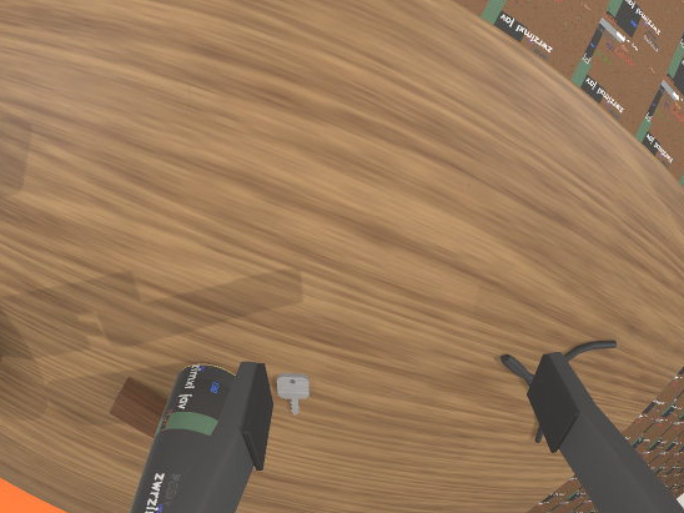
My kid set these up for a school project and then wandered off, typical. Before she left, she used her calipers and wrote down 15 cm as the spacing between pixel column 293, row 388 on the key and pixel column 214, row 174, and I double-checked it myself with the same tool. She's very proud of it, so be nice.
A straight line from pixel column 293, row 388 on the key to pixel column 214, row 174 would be 15 cm long.
